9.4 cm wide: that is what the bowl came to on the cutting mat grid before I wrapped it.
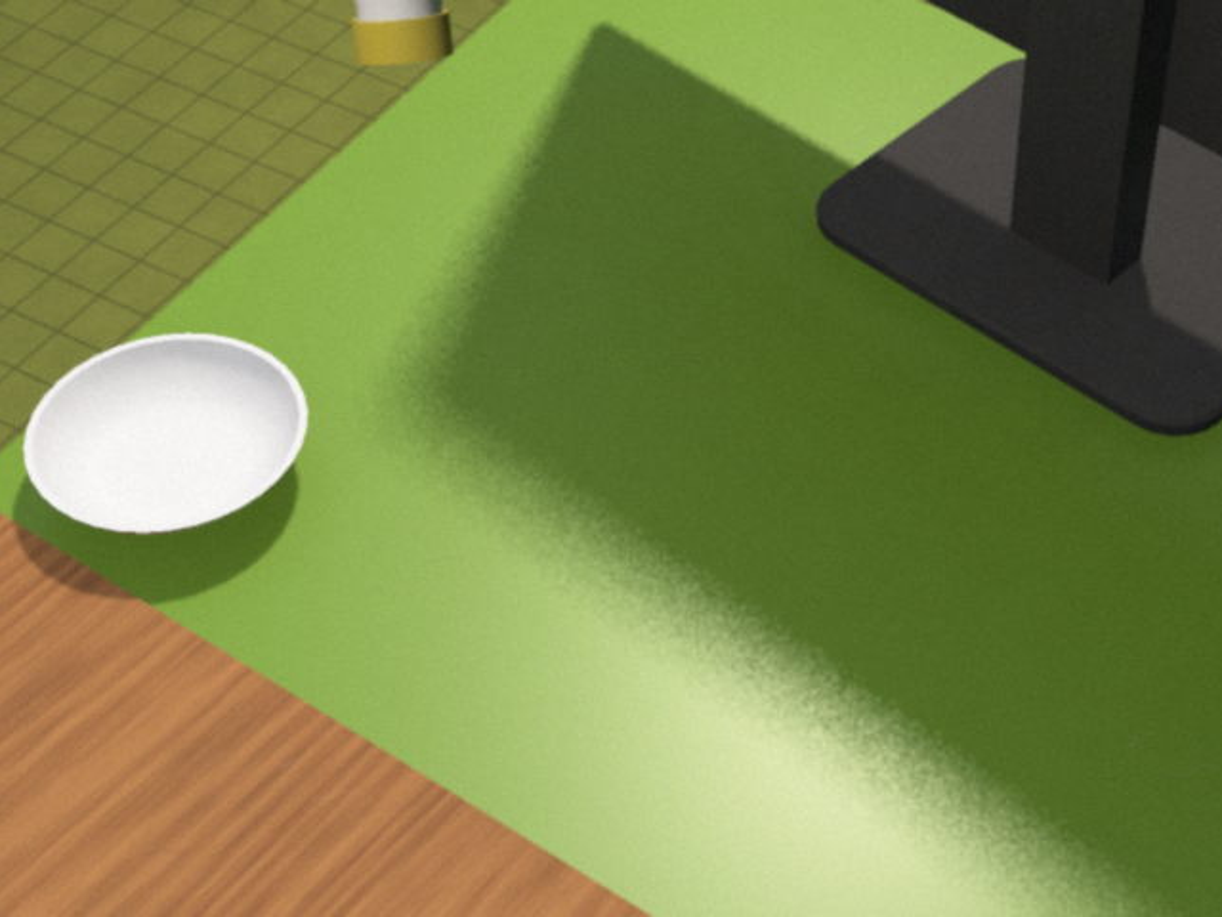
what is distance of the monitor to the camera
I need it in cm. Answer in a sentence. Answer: The camera is 94 cm from the monitor.
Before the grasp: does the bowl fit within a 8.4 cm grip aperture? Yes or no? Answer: no
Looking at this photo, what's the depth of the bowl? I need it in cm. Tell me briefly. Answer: Depth: 87.2 cm.
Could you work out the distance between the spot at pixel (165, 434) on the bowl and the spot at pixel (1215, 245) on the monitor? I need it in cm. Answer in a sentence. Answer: It comes to 39.6 cm.
